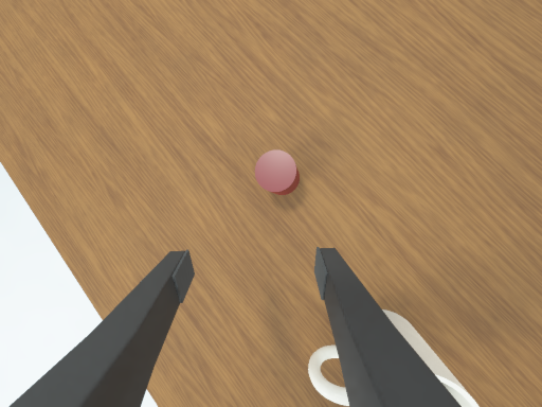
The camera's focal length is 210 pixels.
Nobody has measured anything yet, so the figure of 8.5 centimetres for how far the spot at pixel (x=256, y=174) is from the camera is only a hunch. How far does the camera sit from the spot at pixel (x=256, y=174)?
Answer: 19.4 centimetres
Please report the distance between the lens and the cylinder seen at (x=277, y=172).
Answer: 19 centimetres
